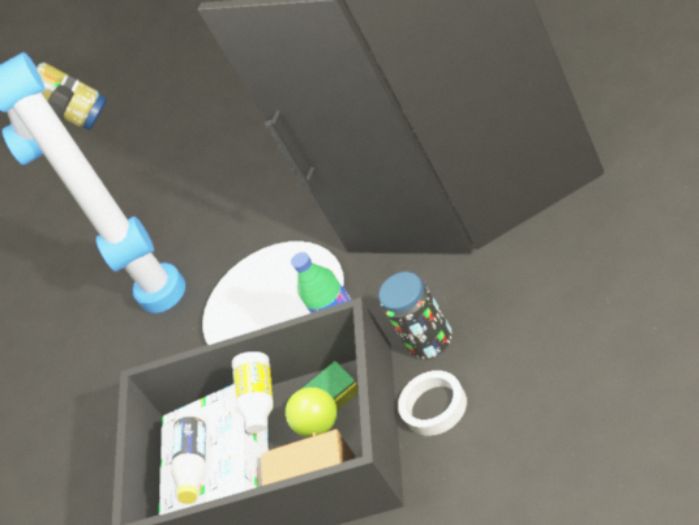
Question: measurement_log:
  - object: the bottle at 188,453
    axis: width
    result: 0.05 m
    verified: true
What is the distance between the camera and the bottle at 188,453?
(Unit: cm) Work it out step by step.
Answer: True size ≈ 5.0 cm (as stated)
Edge pixels: (173, 455), (205, 457)
Size in the image = √((205 − 173)² + (457 − 455)²) = 32 px
Focal length ≈ 1630 px
Depth = focal length × true size ÷ size in the image = 1630 × 5.0 ÷ 32 = 254.7 cm
